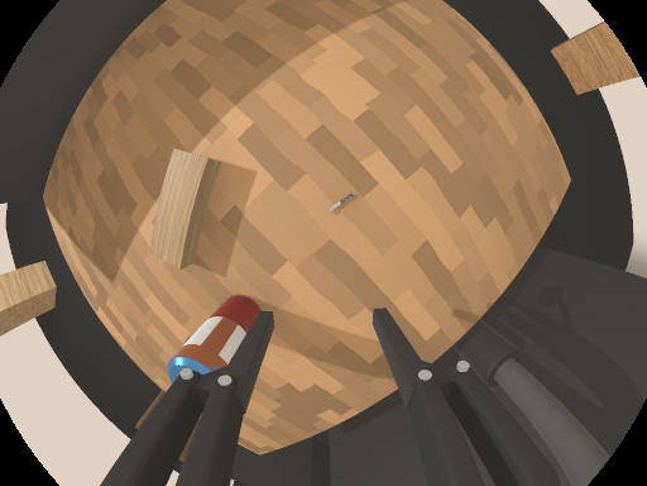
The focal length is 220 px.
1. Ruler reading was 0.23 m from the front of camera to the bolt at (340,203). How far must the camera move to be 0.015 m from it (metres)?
0.215
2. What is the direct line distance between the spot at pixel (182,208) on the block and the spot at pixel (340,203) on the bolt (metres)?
0.168
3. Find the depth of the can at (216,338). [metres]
0.156
